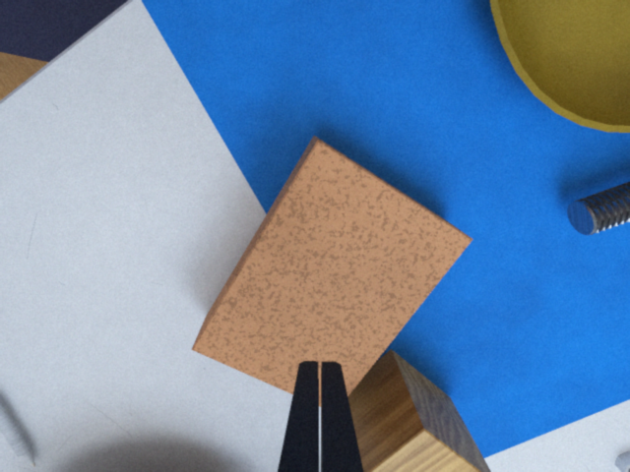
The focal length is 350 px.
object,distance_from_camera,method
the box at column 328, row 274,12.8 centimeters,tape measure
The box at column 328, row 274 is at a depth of 12.8 centimeters.
